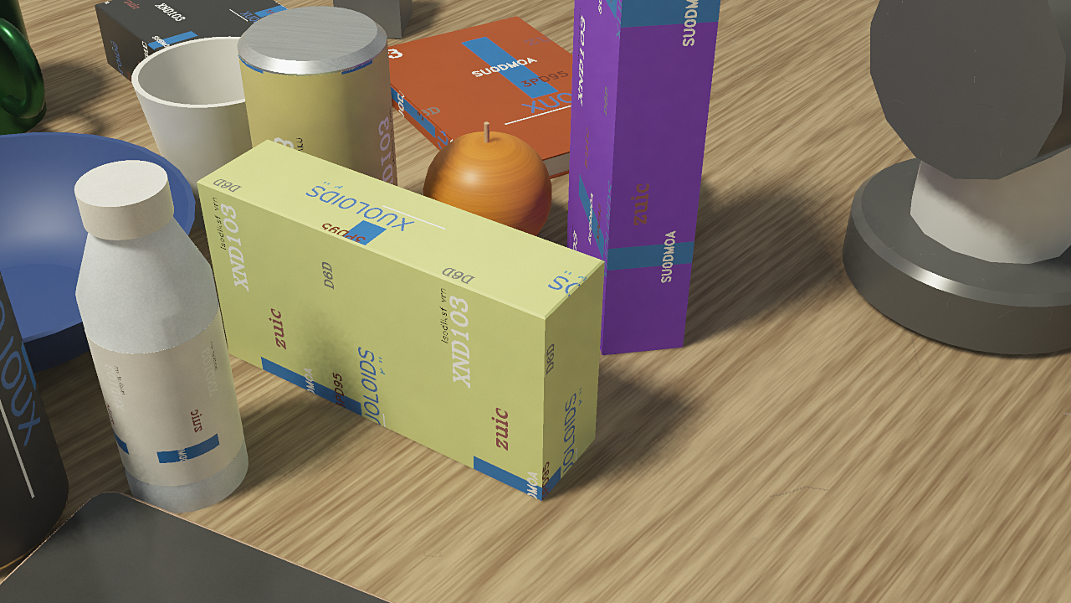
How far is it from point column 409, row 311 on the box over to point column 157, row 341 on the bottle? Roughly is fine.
roughly 9 centimeters

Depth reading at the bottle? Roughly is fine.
roughly 41 centimeters

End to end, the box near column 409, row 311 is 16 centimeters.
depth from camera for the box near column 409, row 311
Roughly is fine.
roughly 41 centimeters

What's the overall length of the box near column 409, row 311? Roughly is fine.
16 centimeters

